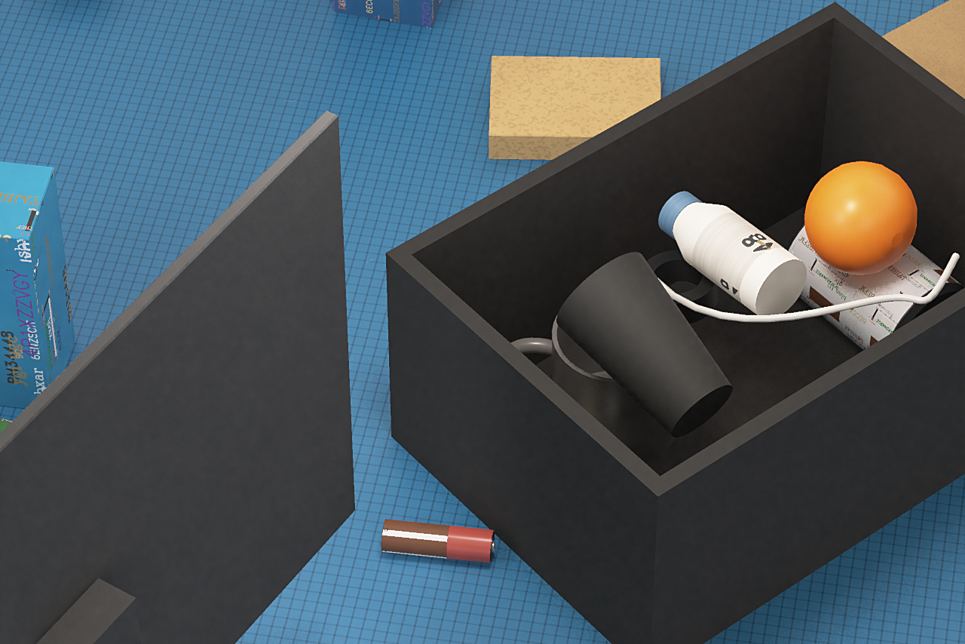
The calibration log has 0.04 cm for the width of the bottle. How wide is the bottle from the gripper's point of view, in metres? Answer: I think there's been a mix-up: it looks like 0.04 meters, not 0.04 cm.
